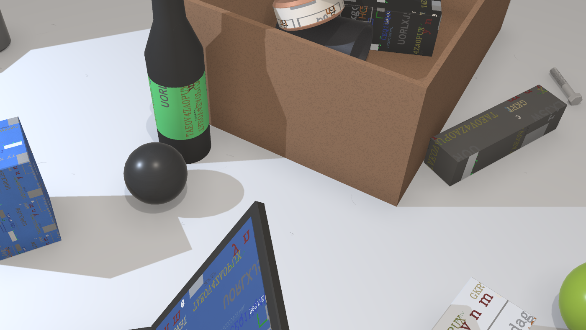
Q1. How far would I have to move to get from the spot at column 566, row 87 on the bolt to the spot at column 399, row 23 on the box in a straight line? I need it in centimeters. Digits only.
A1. 24

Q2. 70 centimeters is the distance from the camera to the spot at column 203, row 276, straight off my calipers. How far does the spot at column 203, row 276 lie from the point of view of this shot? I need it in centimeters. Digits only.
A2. 70

